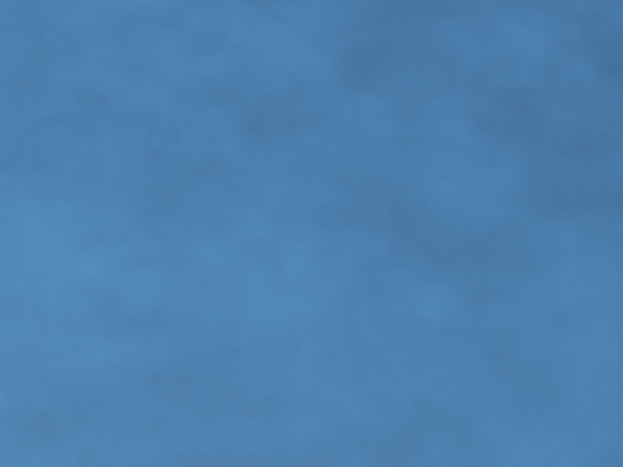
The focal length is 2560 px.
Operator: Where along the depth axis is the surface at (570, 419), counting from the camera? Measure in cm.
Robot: 93.2
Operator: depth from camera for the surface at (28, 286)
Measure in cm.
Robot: 95
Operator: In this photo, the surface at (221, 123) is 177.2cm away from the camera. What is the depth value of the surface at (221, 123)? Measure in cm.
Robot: 177.2
